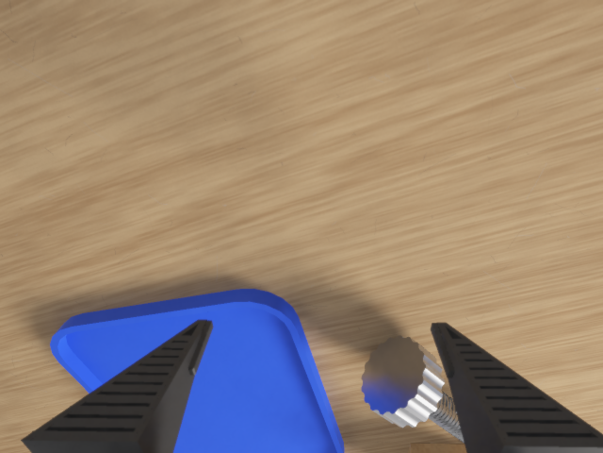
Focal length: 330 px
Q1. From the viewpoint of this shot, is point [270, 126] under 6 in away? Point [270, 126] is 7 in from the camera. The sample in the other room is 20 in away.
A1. nope

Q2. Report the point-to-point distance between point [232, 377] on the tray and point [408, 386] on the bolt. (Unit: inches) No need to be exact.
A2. 6 in

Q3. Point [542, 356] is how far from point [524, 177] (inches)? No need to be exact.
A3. 7 in

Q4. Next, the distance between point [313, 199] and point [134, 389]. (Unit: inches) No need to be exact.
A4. 5 in

